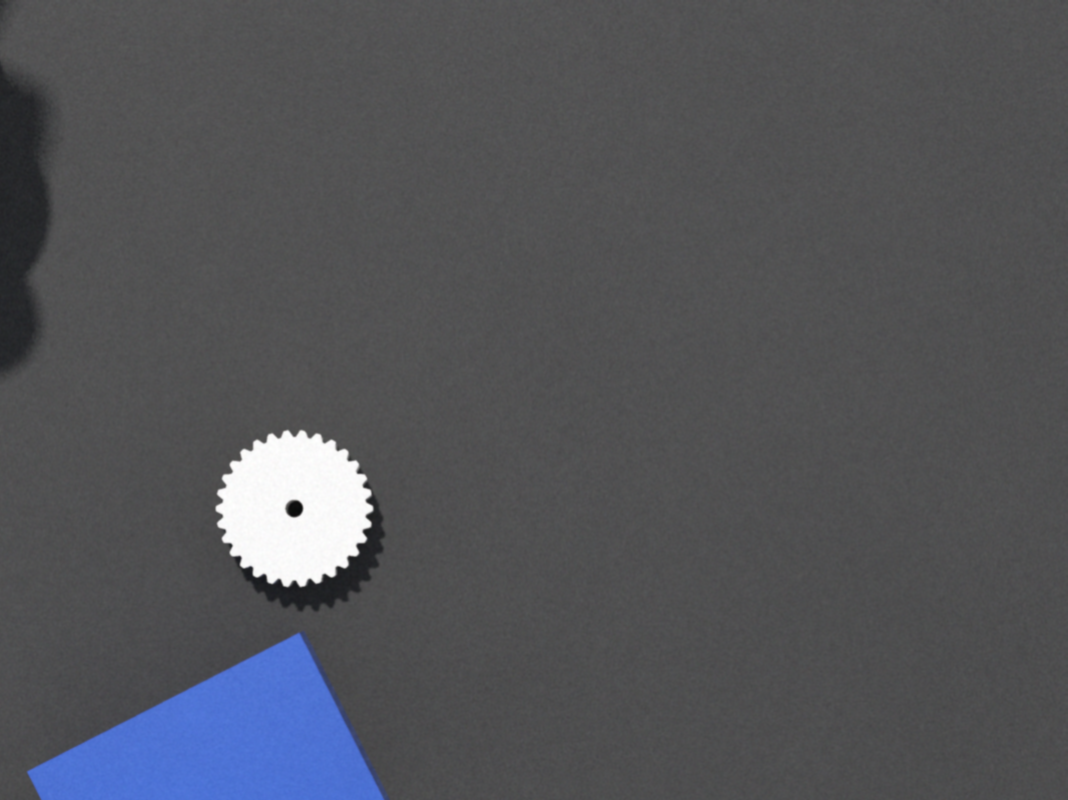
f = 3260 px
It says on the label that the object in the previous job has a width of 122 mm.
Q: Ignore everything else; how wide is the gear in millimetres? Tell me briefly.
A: 46 mm, roughly.
